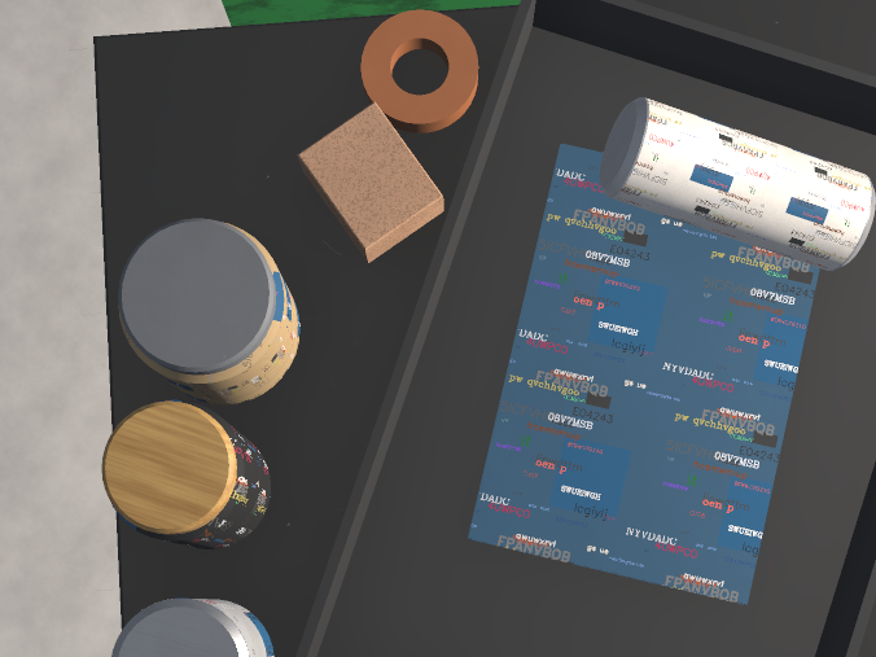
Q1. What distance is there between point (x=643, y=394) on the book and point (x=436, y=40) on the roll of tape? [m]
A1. 0.223

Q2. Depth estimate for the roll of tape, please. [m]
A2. 0.97

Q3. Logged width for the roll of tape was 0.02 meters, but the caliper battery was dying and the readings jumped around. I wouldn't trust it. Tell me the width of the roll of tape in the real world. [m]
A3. 0.063

